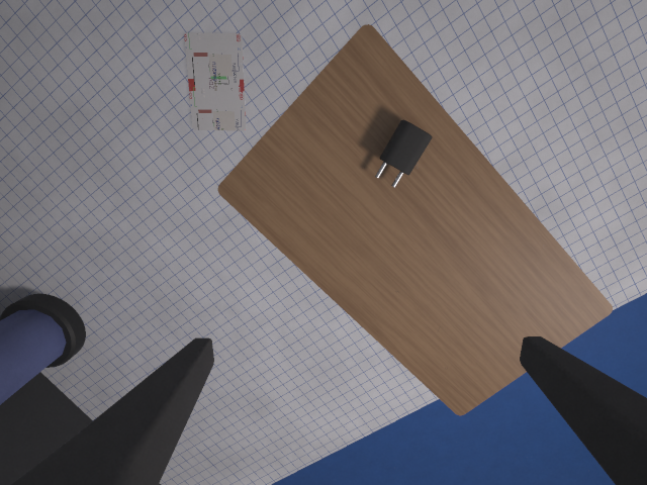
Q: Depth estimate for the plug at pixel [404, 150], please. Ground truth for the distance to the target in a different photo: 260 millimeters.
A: About 325 millimeters.
